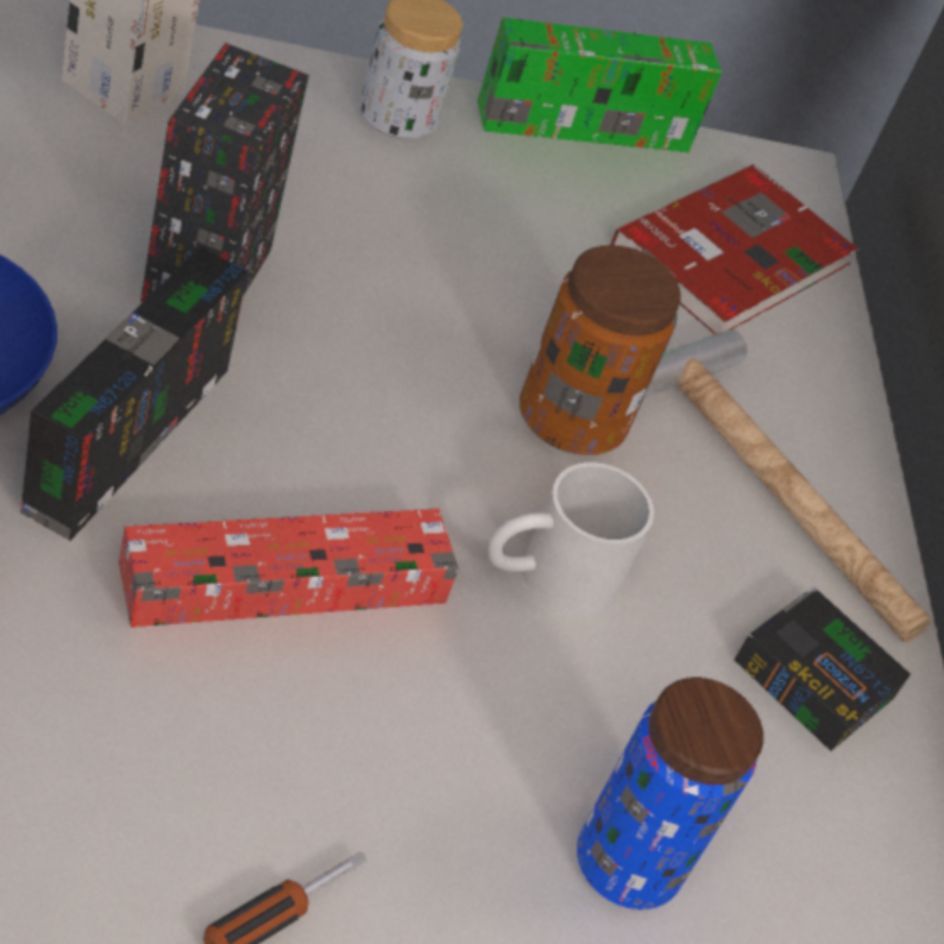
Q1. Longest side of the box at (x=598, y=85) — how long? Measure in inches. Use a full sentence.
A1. The overall length of the box at (x=598, y=85) works out to 7.4 inches.

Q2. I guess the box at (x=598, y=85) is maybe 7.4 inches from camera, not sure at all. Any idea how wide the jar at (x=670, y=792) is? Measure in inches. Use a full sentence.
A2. The span of the jar at (x=670, y=792) from edge to edge is 2.5 inches.

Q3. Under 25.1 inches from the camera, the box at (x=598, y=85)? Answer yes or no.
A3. no

